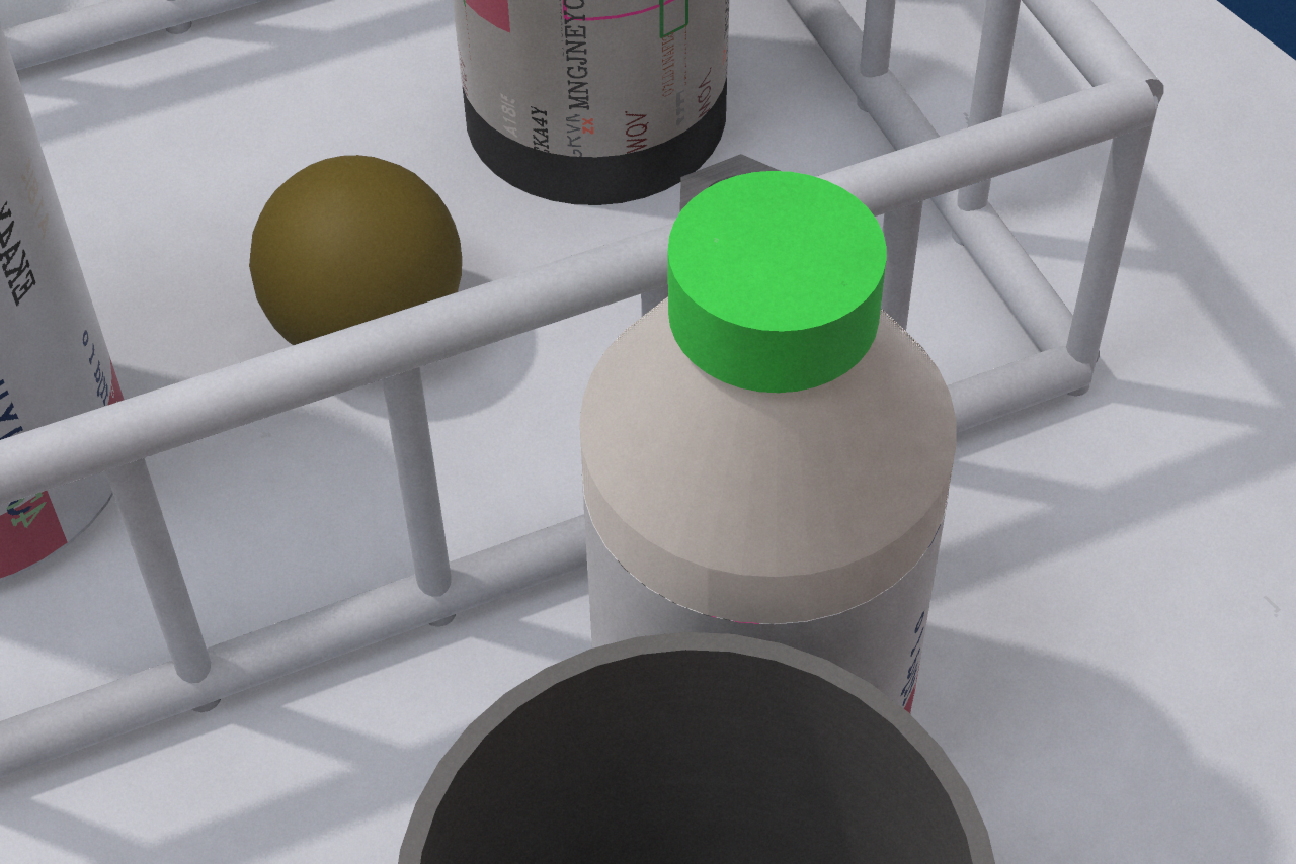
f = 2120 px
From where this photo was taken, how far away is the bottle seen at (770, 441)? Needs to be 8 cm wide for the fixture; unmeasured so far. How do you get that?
True size ≈ 5.6 cm
Edge pixels: (584, 396), (953, 459)
Size in the image = √((953 − 584)² + (459 − 396)²) = 374 px
Depth = focal length × true size ÷ size in the image = 2120 × 5.6 ÷ 374 = 31.7 cm
